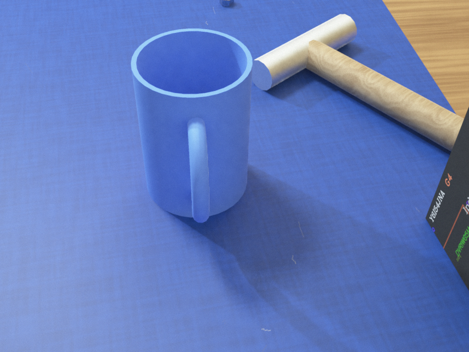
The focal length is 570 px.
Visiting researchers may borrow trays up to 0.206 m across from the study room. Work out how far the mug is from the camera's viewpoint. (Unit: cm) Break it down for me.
Physical size ≈ 6.7 cm
Opposite edges: (139, 125), (249, 125)
Size in the image = 249 - 139 = 110 px
Distance from the camera = focal length · physical size / size in the image = 570 · 6.7 / 110 = 34.7 cm
